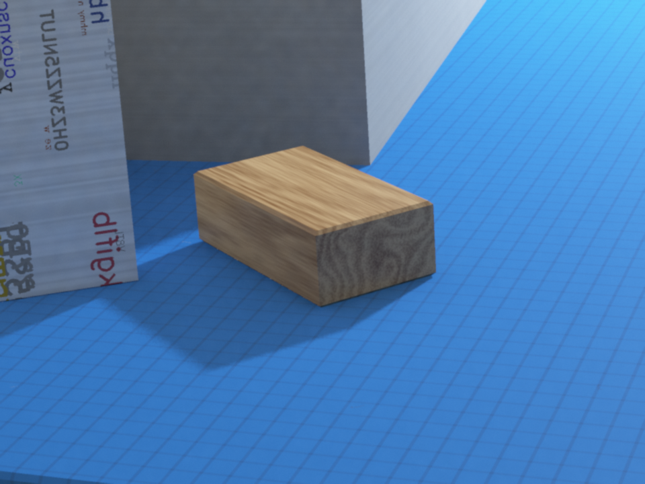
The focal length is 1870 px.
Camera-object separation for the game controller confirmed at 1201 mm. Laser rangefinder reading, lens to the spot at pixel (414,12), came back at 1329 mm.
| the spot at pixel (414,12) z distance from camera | 1329 mm. |
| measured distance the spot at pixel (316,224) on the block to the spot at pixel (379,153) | 257 mm. |
